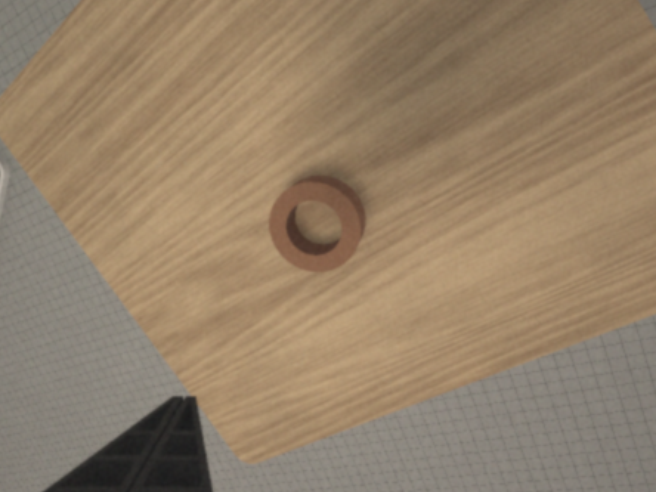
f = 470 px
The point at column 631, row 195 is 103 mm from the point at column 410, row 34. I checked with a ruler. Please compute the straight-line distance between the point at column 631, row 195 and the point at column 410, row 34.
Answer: 103 mm
